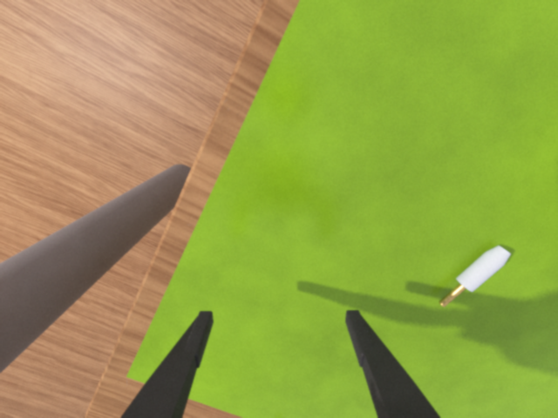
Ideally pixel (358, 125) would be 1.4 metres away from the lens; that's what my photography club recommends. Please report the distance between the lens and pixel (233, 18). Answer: Approximately 0.62 metres
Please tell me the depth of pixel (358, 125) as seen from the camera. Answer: Approximately 0.125 metres
